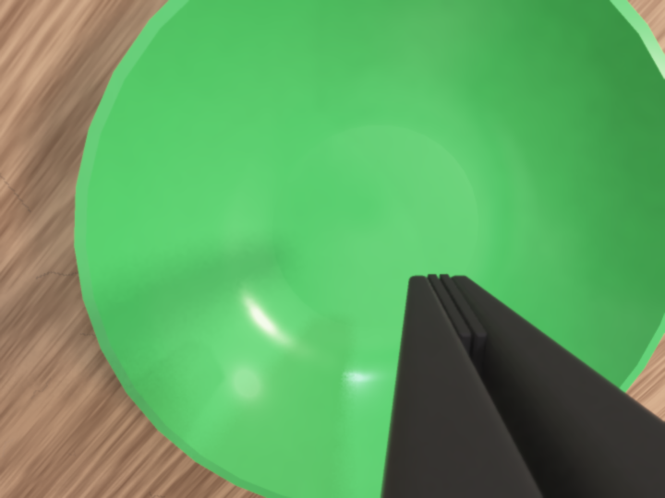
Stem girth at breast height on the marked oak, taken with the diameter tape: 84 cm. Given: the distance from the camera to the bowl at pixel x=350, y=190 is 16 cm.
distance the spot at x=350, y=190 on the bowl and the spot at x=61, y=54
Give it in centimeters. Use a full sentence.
The vector from the spot at x=350, y=190 on the bowl to the spot at x=61, y=54 has a length of 10.4 cm.
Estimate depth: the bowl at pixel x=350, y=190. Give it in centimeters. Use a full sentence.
The z-distance from the camera to the bowl at pixel x=350, y=190 is 16 cm.
